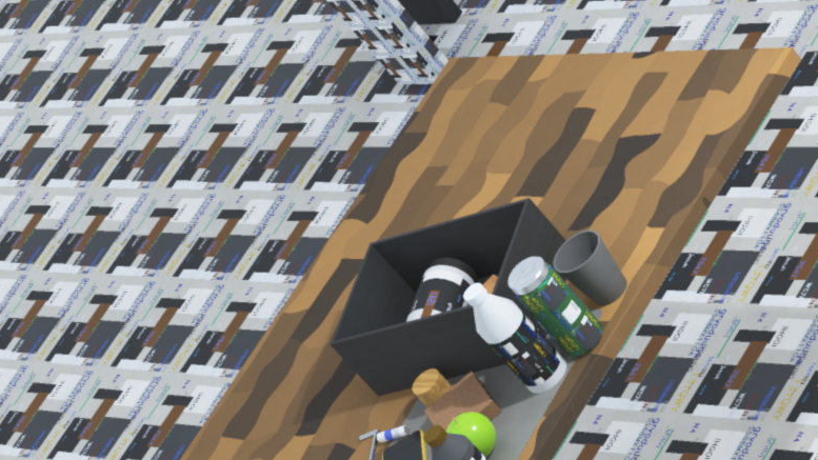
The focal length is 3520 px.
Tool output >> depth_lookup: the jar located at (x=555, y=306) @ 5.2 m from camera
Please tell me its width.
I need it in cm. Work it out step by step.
Depth ≈ 520.0 cm (your figure)
Opposite edges: (537, 321), (572, 291)
Apparent size = sqrt((572 - 537)^2 + (321 - 291)^2) = 46 px
Actual size = depth * apparent size / focal length = 520.0 * 46 / 3520 = 6.8 cm
